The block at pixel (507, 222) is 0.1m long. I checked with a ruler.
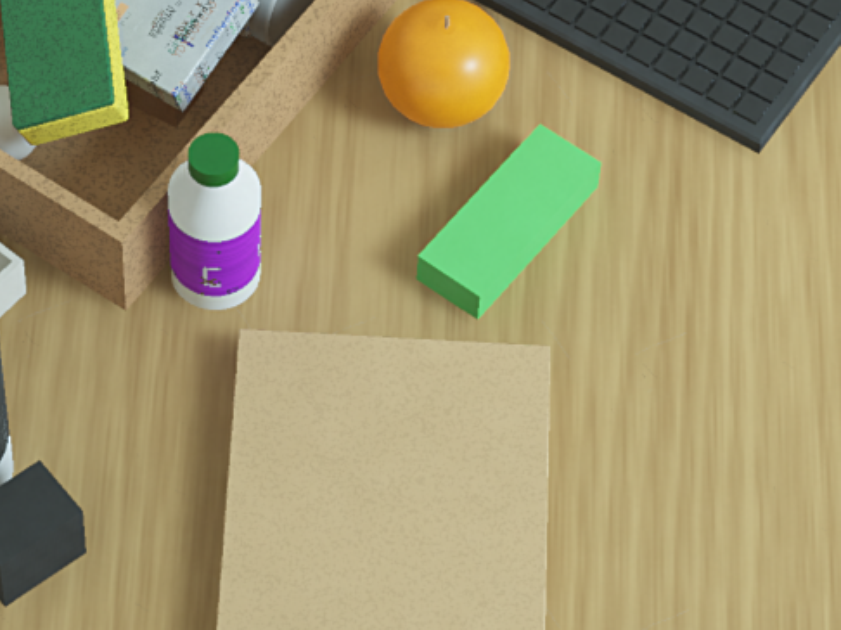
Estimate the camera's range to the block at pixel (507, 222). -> 1.65m.
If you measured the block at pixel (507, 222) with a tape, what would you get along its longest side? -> 0.1m.
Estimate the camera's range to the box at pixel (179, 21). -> 1.67m.
